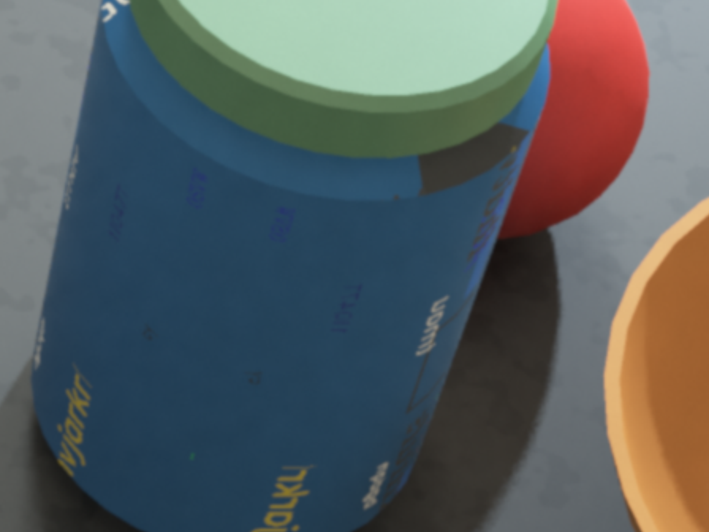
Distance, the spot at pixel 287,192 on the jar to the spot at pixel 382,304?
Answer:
0.036 meters
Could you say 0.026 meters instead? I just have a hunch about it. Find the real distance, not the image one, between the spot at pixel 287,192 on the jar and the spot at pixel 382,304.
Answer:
0.036 meters
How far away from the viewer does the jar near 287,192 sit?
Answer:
0.488 meters
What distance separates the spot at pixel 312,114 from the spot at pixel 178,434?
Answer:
0.087 meters
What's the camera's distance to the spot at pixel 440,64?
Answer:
0.485 meters
